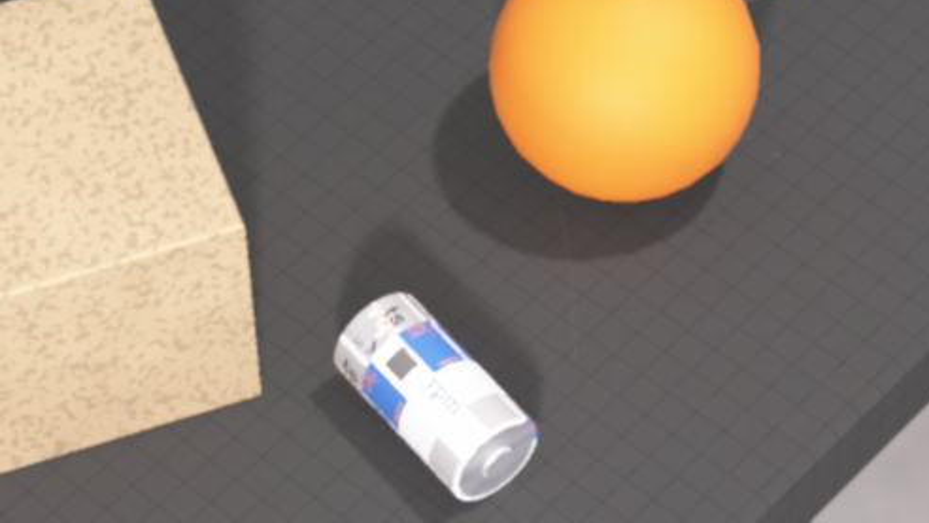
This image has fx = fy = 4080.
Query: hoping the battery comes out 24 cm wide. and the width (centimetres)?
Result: 2.5
